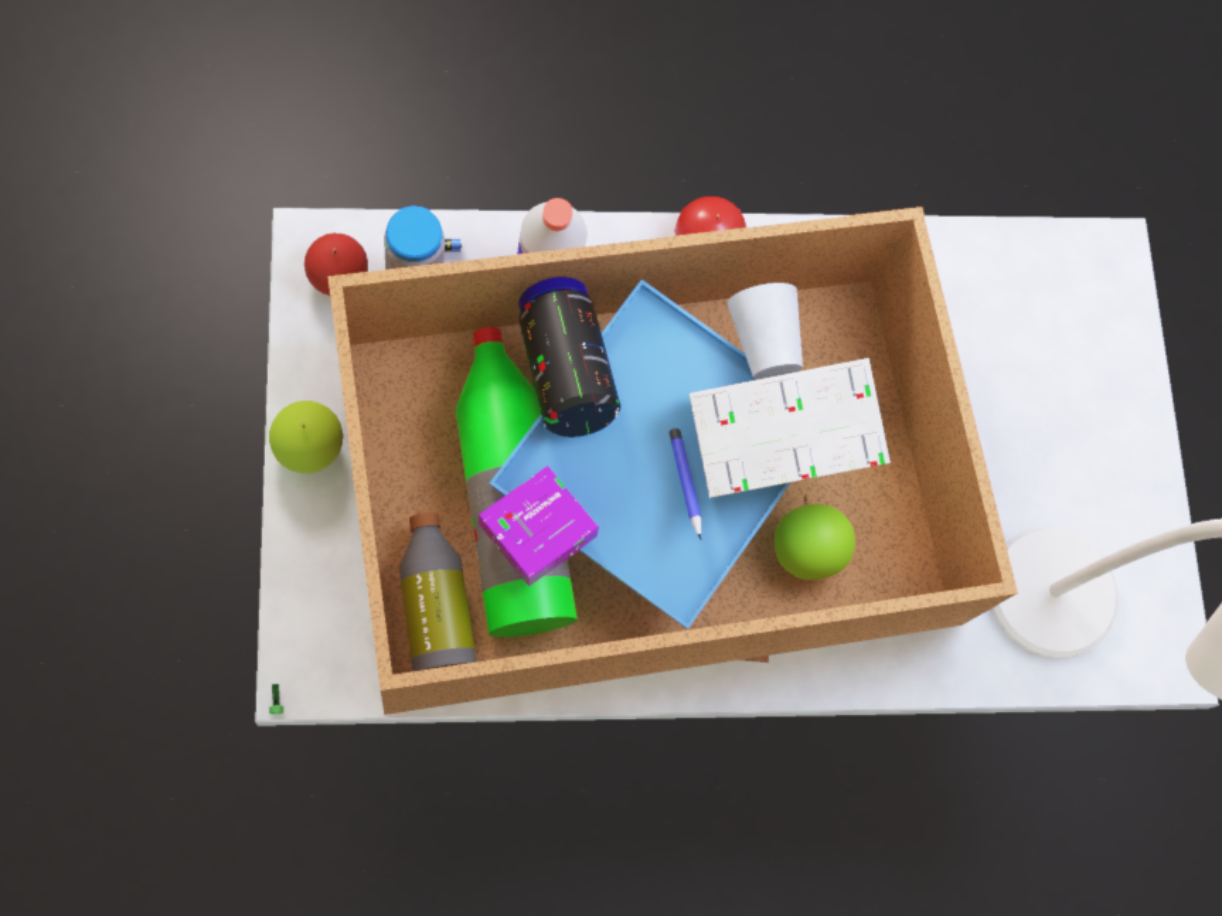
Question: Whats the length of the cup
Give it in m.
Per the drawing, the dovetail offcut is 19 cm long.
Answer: approximately 0.09 metres

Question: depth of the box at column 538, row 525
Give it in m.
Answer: approximately 1.57 metres

